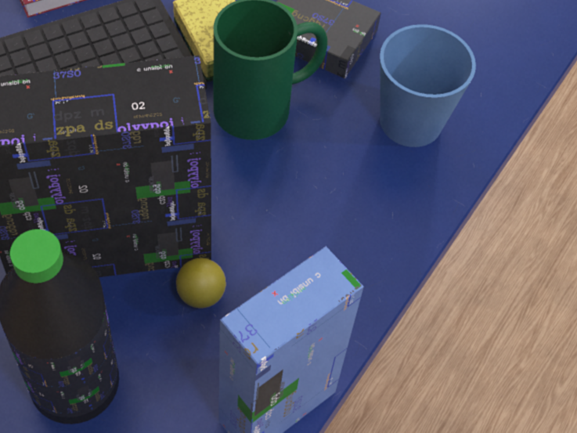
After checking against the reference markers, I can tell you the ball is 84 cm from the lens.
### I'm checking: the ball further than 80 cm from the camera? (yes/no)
yes

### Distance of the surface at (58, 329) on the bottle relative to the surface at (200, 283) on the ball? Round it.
19 cm

